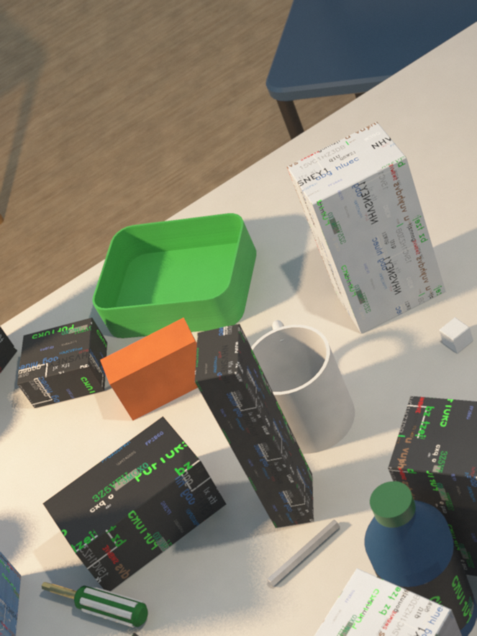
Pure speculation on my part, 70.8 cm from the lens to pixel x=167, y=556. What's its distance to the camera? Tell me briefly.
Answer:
Depth: 107.1 cm.
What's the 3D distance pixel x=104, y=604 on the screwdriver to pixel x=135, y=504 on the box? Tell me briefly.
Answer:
Just about 9 cm.
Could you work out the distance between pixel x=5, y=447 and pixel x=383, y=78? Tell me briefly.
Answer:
106.7 cm
